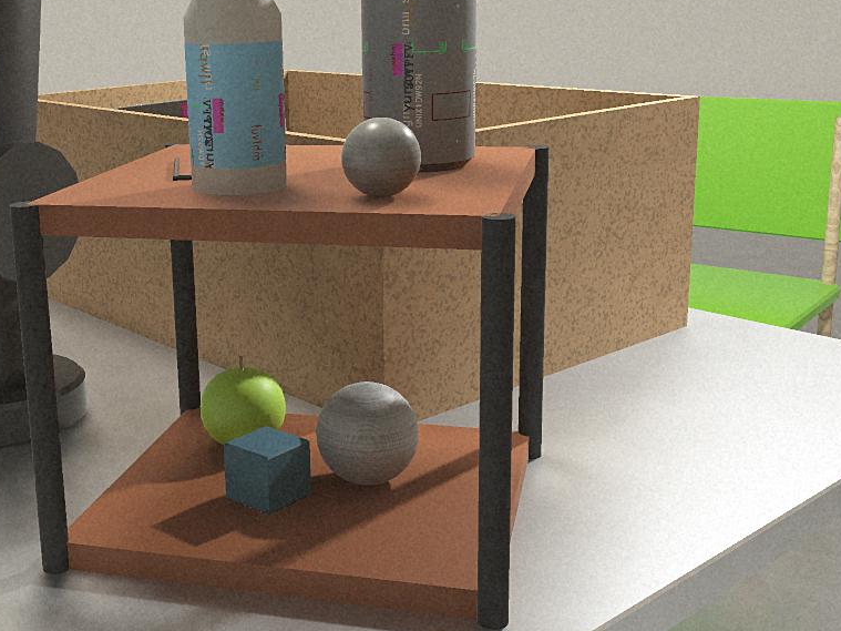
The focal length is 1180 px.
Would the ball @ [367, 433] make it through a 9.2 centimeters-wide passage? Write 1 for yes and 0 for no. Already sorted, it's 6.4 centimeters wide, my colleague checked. 1
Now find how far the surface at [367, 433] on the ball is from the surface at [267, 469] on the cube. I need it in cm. About 6.7 centimeters
